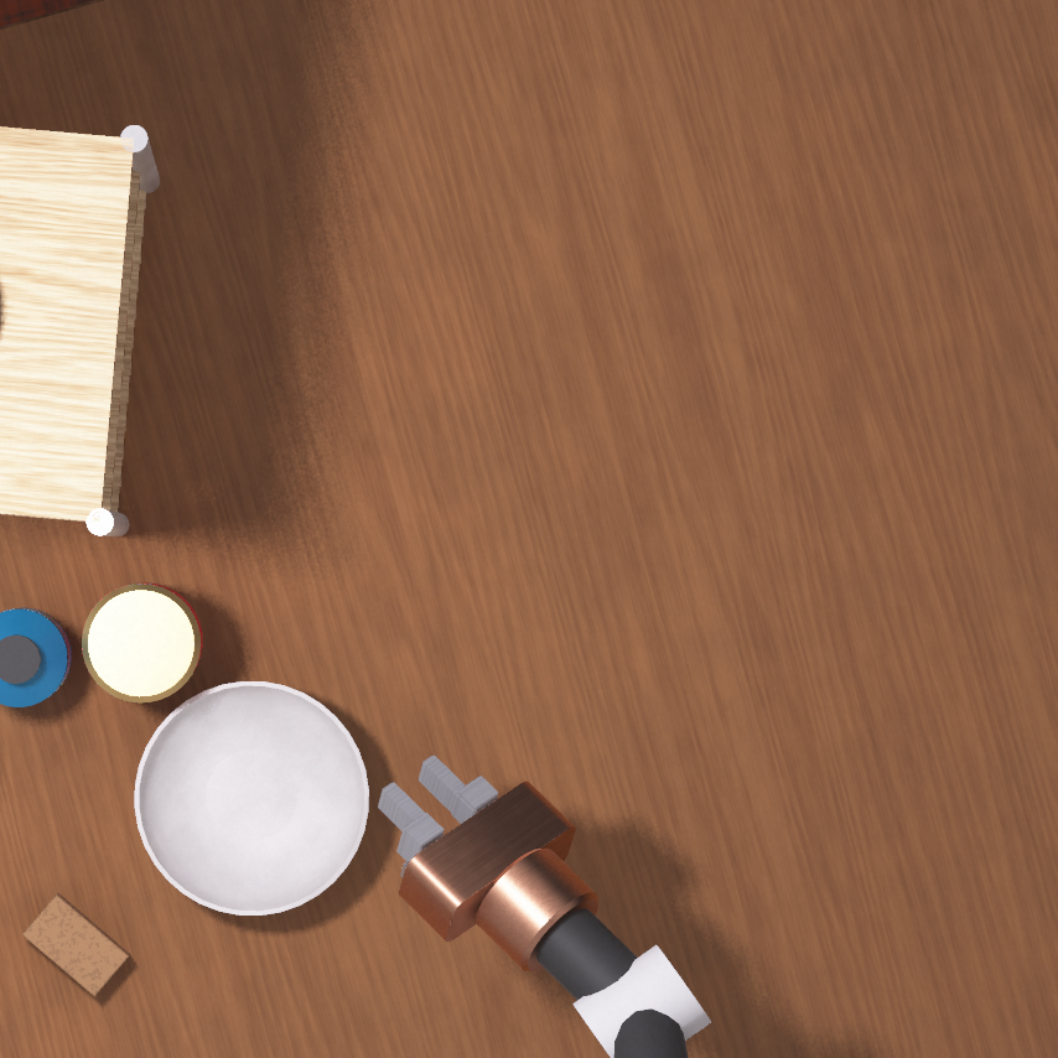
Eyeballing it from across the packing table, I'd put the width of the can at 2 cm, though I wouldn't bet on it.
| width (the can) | 7 cm |
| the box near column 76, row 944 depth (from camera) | 365 cm |
